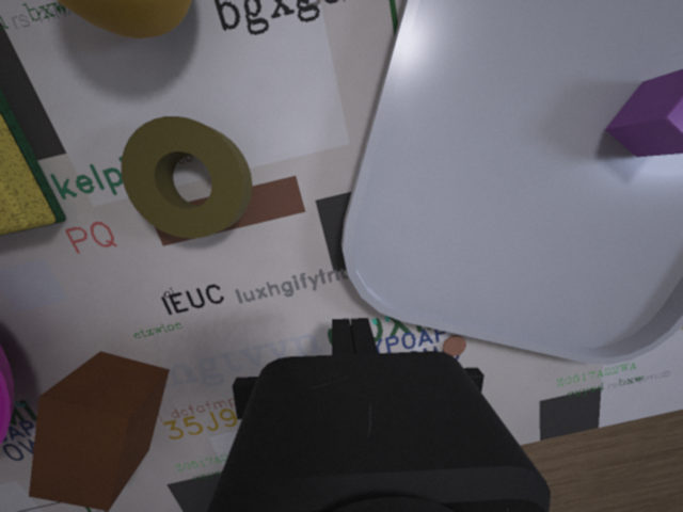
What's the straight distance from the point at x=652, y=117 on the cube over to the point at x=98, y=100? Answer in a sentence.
As the crow flies, the point at x=652, y=117 on the cube to the point at x=98, y=100 is 0.316 meters.
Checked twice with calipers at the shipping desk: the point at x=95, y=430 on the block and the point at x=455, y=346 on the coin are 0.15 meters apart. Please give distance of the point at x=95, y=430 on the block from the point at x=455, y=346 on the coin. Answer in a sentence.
From the point at x=95, y=430 on the block to the point at x=455, y=346 on the coin it is 0.15 meters.
